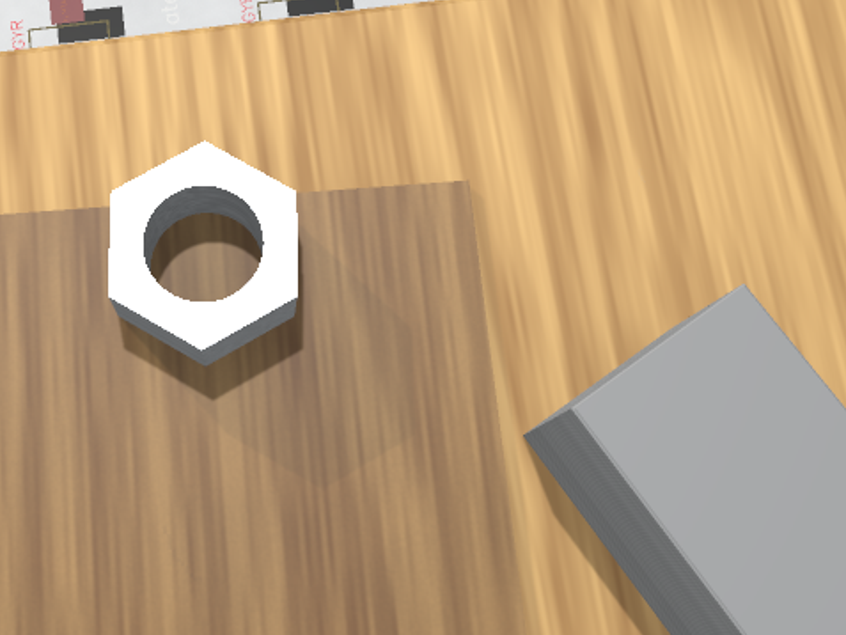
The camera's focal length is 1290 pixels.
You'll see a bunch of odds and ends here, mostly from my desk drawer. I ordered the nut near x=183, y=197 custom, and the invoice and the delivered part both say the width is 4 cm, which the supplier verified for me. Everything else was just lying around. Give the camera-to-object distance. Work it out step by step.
Actual size ≈ 4.0 cm (as stated)
Endpoints: (110, 253), (295, 253)
Apparent size = 295 - 110 = 185 px
Distance from the camera = focal length · actual size / apparent size = 1290 · 4.0 / 185 = 27.9 cm
